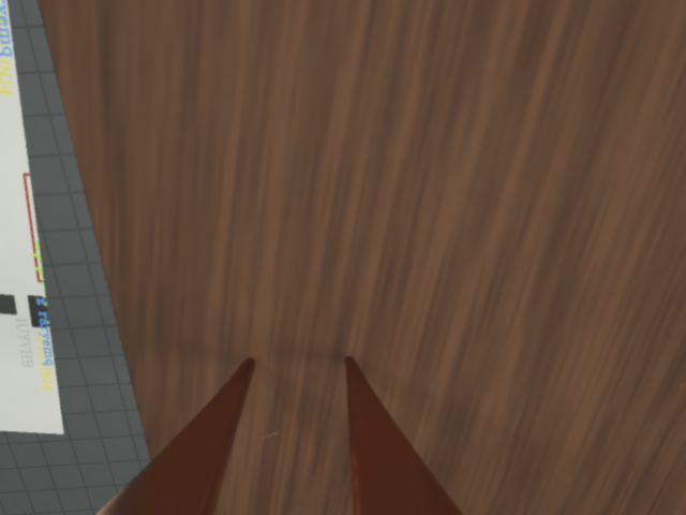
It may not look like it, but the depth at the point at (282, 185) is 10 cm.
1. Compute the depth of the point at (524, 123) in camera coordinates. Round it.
10 cm.
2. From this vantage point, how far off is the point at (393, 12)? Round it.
The camera is 9 cm from the point at (393, 12).
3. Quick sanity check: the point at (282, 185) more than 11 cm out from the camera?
Nope.
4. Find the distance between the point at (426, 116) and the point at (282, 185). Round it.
It comes to 3 cm.
